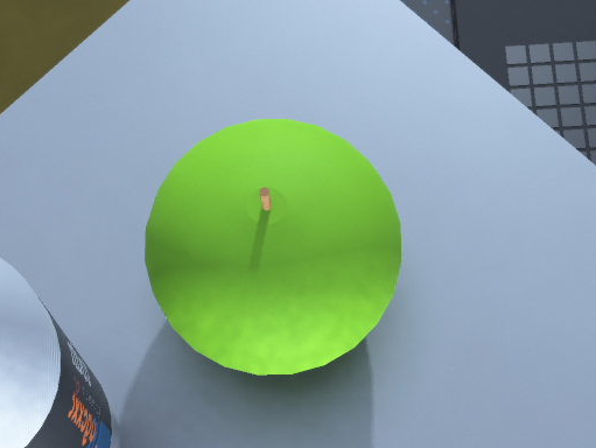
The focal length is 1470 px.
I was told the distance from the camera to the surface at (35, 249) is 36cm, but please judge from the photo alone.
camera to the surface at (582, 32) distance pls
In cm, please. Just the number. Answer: 117.4
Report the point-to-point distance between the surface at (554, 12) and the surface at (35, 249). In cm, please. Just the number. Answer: 80.6
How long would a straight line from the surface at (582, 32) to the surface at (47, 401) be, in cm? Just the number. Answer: 90.6
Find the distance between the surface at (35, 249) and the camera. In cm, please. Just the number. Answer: 45
